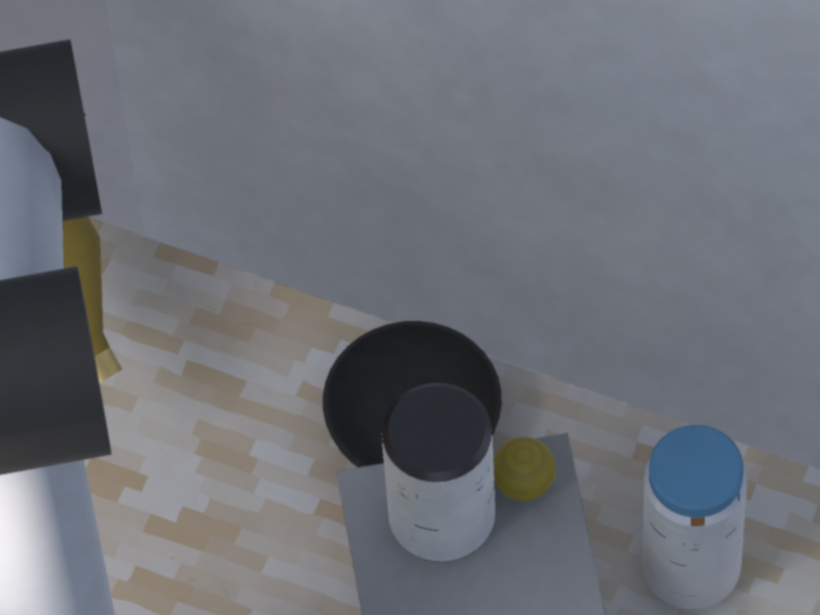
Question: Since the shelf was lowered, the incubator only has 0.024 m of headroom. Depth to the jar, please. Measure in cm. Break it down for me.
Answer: True span ≈ 6.2 cm
Edges: (644, 515), (744, 518)
Span in the image = √((744 − 644)² + (518 − 515)²) = 100 px
Focal length ≈ 4740 px
Distance from the camera = focal length × true span / span in the image = 4740 × 6.2 / 100 = 293.9 cm
